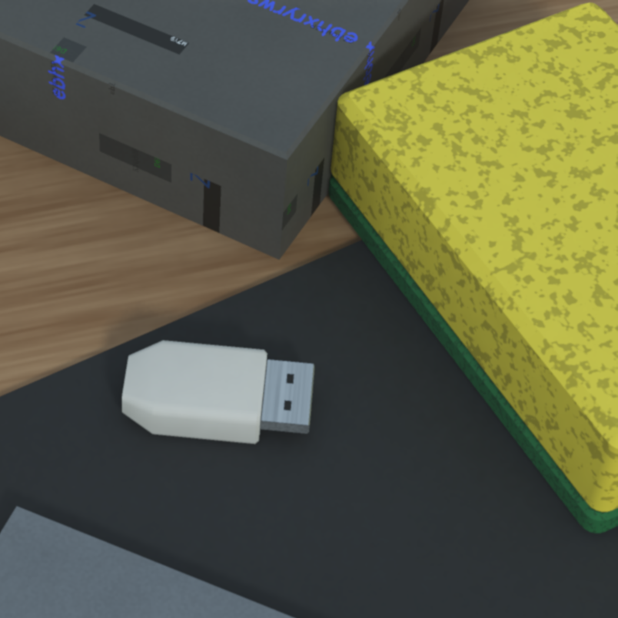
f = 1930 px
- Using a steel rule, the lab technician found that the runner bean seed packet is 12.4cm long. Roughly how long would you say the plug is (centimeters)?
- 3.4cm
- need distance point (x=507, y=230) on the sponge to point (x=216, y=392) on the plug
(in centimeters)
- 6cm
